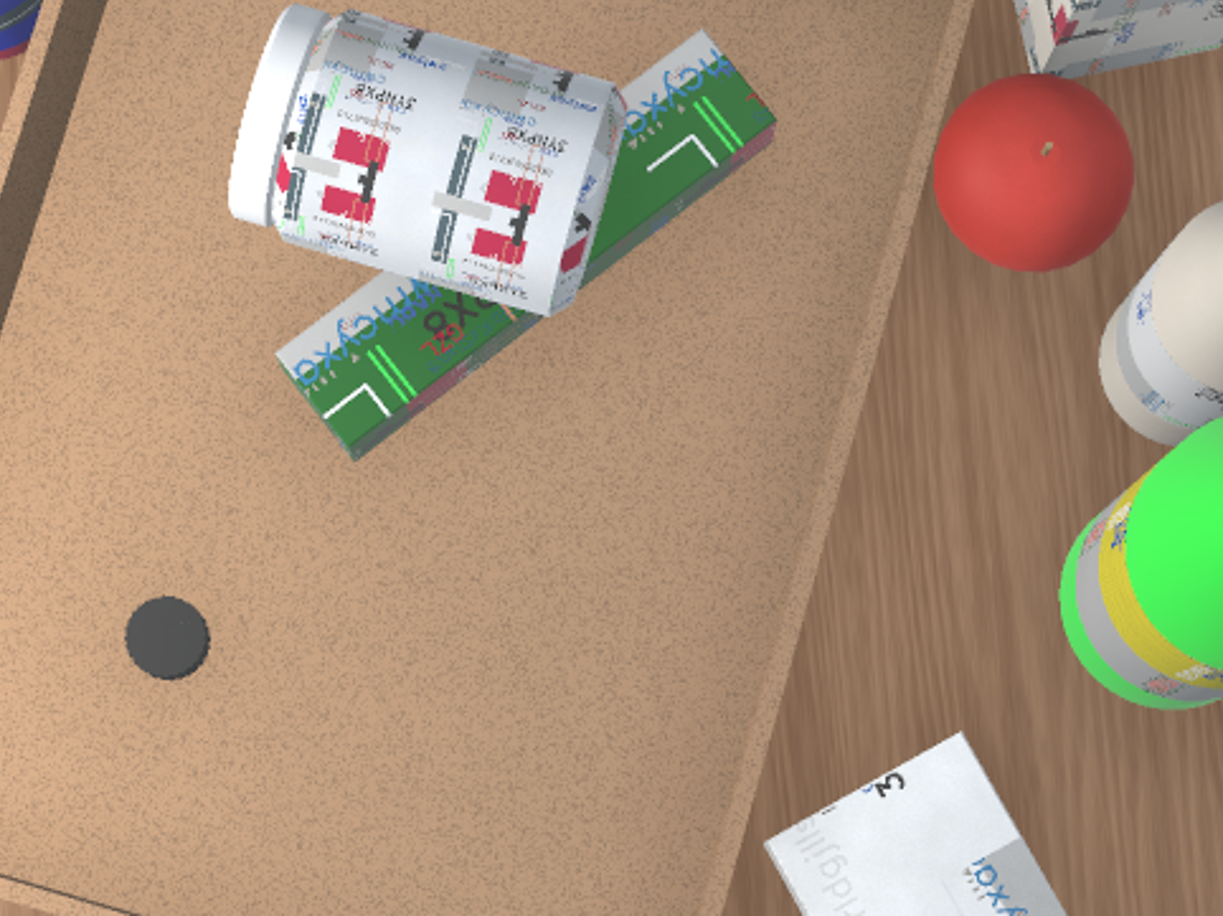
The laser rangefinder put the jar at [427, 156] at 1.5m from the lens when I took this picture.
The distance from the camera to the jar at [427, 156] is 1.5m.
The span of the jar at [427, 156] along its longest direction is 0.154m.
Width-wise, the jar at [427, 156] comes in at 0.101m.
